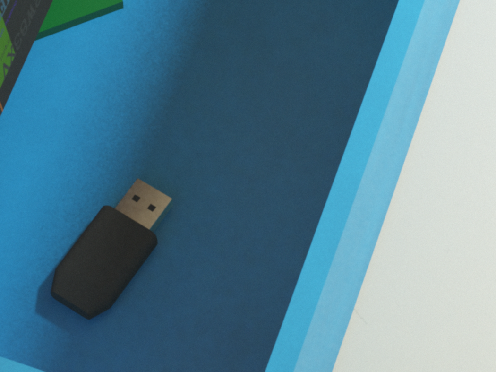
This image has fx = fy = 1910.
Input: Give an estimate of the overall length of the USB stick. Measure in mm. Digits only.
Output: 42
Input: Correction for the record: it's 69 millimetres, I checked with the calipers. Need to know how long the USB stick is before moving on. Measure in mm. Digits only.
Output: 69
